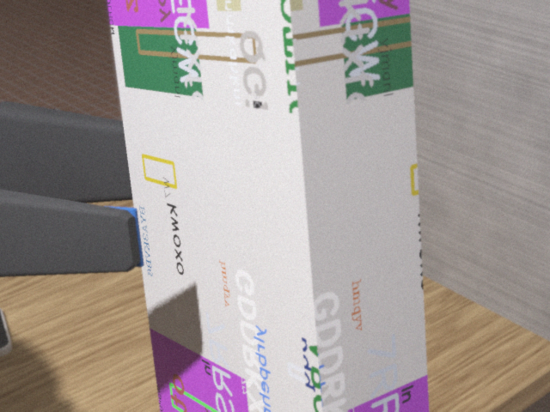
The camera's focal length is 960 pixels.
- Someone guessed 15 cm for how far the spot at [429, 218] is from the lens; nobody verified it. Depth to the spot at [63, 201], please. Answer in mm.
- 246 mm
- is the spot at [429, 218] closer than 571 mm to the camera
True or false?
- False
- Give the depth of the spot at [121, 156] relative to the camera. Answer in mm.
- 328 mm
